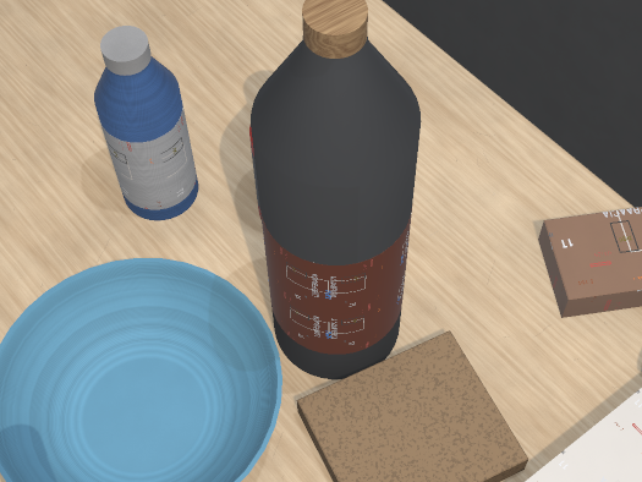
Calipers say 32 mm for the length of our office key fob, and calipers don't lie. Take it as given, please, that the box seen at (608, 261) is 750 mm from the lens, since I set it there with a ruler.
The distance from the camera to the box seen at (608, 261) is 750 mm.
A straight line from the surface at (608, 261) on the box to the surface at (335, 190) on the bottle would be 287 mm long.
